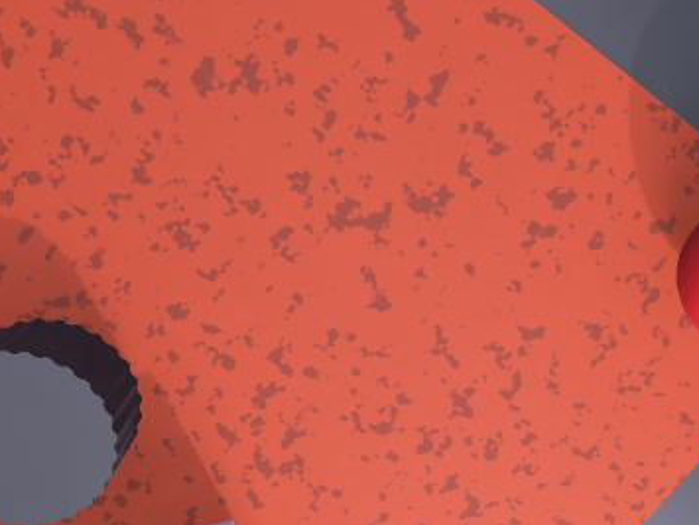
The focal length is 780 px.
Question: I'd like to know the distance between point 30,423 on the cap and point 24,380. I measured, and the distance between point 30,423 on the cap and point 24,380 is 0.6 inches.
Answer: 0.6 inches

